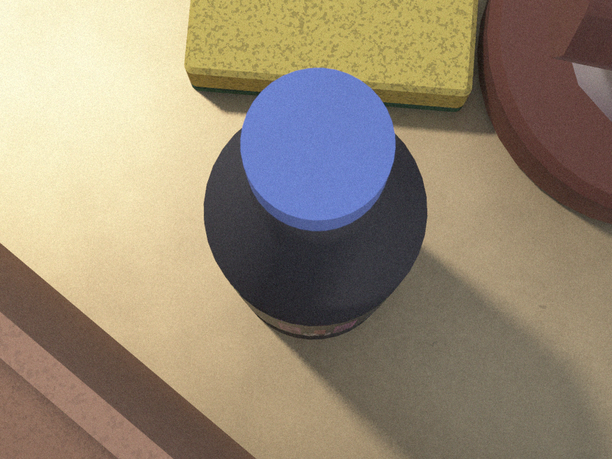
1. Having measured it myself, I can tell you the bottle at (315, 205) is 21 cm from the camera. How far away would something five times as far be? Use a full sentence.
That would be 105 cm.
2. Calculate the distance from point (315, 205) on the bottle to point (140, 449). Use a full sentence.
A straight line from point (315, 205) on the bottle to point (140, 449) would be 7.8 cm long.
